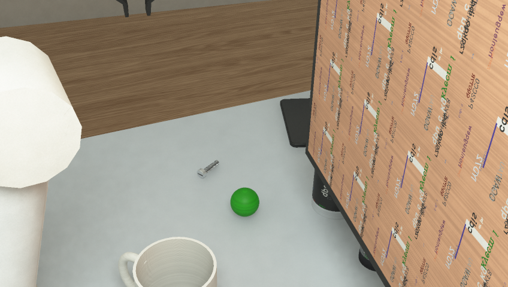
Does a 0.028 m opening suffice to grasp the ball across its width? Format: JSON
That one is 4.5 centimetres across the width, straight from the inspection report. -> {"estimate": false}
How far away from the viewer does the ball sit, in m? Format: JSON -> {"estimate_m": 0.896}
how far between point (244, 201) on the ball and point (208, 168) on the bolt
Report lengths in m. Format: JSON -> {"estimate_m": 0.136}
